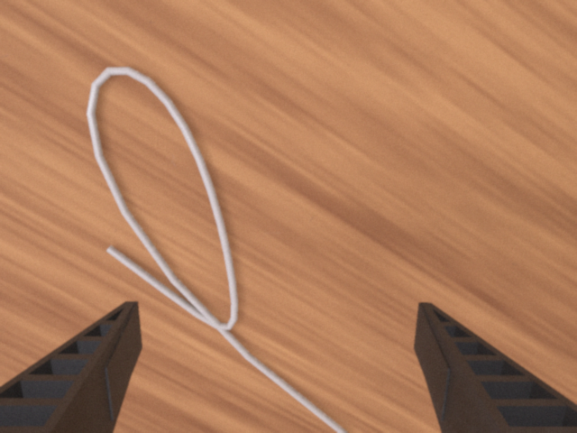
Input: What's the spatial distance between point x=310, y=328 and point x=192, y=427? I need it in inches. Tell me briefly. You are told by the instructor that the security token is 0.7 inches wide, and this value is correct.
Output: roughly 3 inches
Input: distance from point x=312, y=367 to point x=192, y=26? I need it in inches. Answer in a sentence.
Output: It's about 5.9 inches.
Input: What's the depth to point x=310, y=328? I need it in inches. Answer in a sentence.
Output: I'd estimate 9.6 inches.
